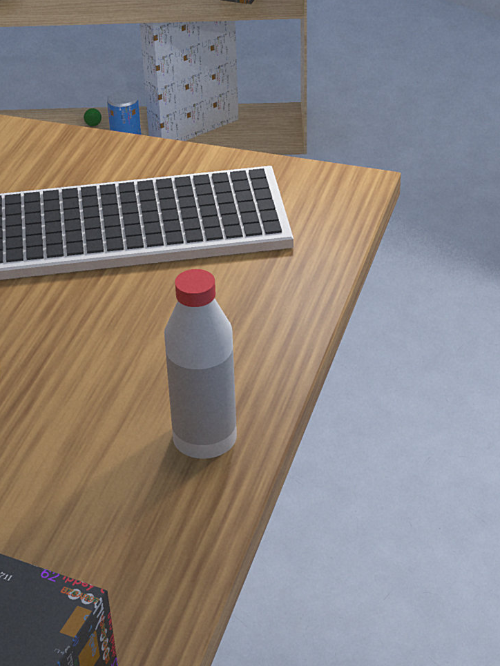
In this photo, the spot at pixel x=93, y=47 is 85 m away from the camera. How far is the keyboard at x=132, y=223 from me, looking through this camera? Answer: It's 1.338 m away.
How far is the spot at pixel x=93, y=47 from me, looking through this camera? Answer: It looks closer to 3.372 m, so I'd double-check that 85 m.
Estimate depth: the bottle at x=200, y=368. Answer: I'd estimate 1.05 m.
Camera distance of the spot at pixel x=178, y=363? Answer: Somewhere near 1.053 m.
